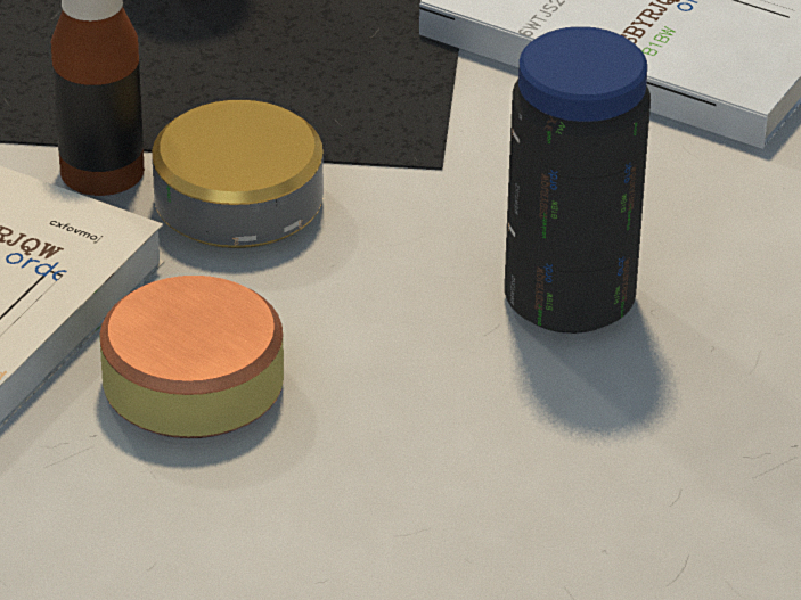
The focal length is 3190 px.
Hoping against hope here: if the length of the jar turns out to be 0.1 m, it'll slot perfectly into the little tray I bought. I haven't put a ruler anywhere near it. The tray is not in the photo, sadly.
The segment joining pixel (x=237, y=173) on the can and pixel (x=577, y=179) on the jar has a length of 0.19 m.
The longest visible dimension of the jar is 0.15 m.
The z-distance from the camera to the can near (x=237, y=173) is 1.56 m.
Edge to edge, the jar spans 0.06 m.
